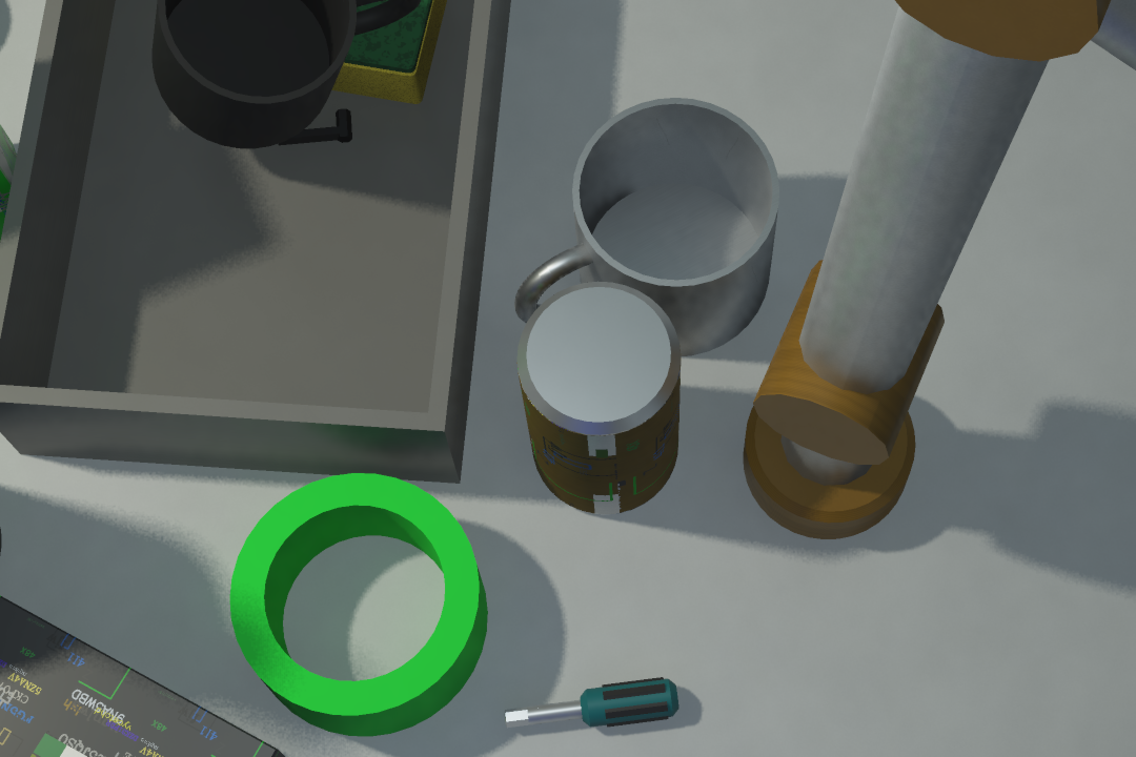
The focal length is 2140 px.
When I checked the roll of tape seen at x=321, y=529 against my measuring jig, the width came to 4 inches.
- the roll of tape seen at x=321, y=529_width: 4 inches
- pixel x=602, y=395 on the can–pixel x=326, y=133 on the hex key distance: 10 inches
